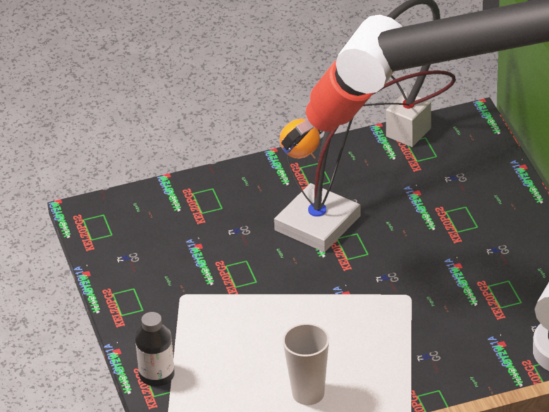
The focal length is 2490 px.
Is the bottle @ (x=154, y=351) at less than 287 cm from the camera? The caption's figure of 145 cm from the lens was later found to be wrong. nope
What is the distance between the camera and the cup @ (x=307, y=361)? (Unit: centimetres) 368 cm
